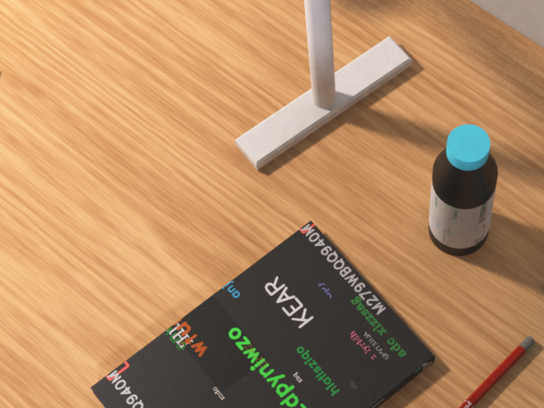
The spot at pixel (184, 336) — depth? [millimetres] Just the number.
1090
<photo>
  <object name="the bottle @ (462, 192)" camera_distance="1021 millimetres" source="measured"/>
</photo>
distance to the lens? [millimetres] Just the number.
1021
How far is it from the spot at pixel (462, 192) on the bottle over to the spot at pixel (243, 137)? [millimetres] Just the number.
218
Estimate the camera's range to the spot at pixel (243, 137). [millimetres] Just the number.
1161
